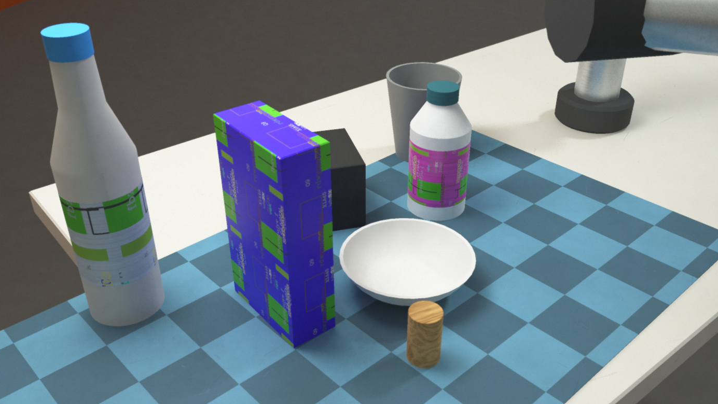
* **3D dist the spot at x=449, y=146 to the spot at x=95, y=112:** 31.1 centimetres
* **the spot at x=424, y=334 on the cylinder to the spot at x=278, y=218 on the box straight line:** 13.3 centimetres
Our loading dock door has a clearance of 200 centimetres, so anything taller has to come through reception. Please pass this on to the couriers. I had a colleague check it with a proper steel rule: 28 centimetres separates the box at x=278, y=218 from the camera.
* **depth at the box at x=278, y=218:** 28 centimetres
